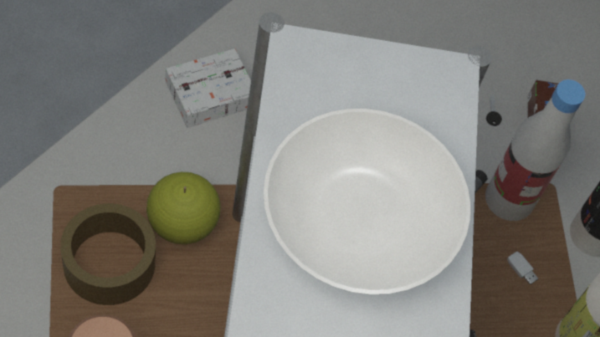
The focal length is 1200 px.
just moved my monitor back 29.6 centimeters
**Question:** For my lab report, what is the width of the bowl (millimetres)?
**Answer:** approximately 162 mm

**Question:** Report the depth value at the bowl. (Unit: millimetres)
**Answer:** approximately 958 mm

